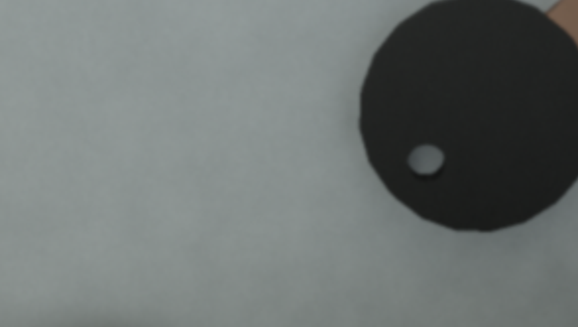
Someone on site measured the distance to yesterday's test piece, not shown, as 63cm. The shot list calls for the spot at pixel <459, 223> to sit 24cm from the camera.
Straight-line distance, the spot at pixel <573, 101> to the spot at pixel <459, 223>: 2cm.
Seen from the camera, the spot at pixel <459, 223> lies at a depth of 12cm.
